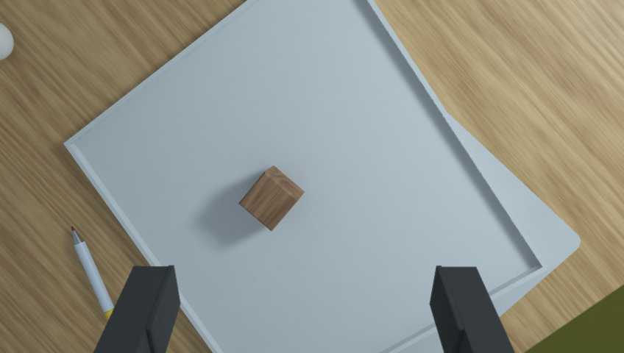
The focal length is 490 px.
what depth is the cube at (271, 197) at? Roughly 386 millimeters.
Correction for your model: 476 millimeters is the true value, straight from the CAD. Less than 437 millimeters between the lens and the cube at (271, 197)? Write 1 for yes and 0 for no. 0
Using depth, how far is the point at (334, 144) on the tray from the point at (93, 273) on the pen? Straight line: 314 millimeters.
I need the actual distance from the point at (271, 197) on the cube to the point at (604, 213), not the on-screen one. It comes to 329 millimeters.
